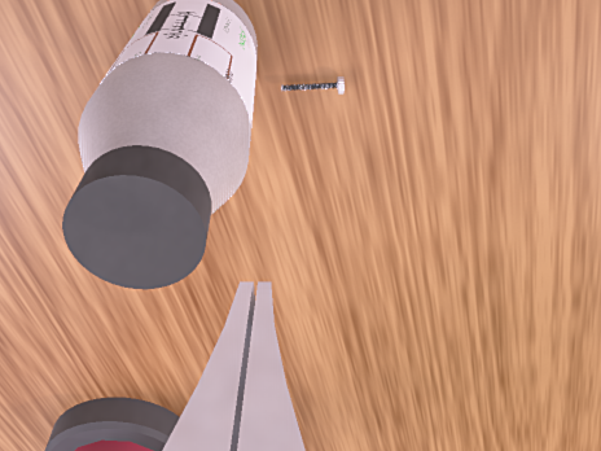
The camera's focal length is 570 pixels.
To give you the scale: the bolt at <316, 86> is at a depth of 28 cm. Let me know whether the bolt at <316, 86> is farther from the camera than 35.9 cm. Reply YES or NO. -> NO
